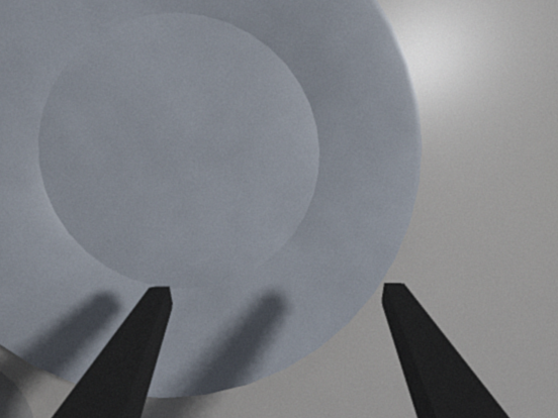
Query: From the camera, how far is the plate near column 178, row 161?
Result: Around 6.8 inches
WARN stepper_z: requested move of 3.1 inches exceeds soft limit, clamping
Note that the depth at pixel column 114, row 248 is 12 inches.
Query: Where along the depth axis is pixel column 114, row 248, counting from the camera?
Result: 12 inches
